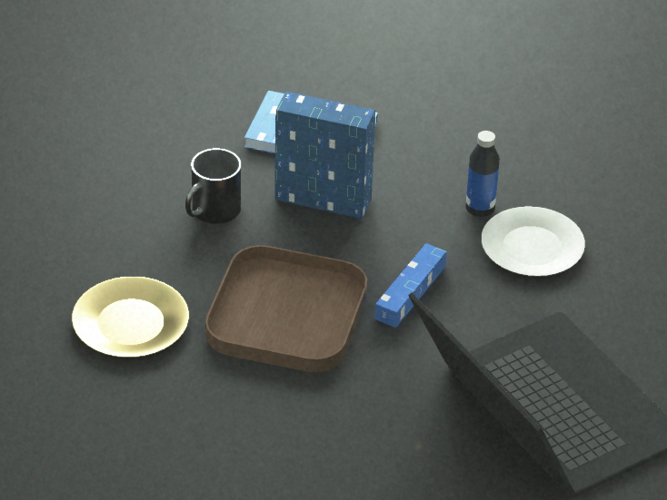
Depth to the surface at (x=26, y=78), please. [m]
4.6
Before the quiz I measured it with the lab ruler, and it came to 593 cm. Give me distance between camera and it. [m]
5.93
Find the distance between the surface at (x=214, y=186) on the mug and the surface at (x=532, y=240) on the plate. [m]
0.73
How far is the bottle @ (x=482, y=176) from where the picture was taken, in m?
5.51
